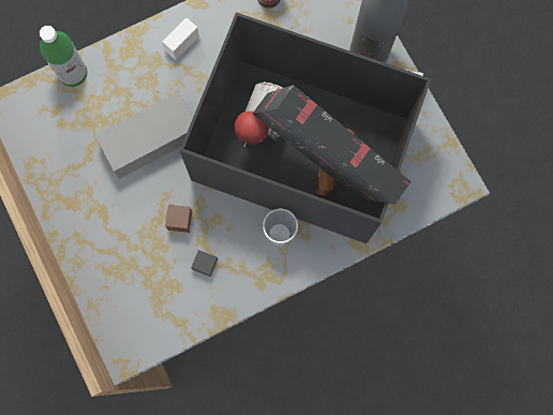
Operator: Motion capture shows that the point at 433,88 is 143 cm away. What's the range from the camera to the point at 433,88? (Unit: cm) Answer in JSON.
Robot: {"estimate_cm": 143}
